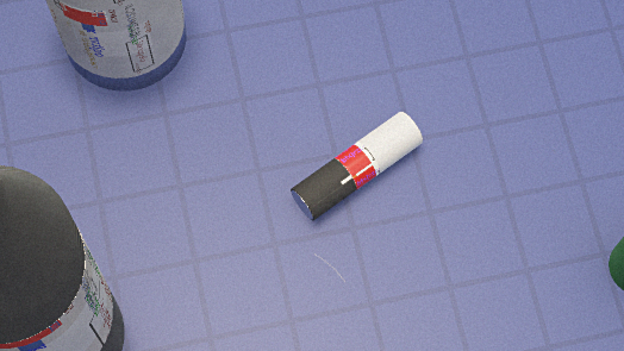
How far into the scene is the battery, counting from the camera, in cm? 59.1
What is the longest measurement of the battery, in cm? 6.7
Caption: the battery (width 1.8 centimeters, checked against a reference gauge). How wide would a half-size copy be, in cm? 0.9
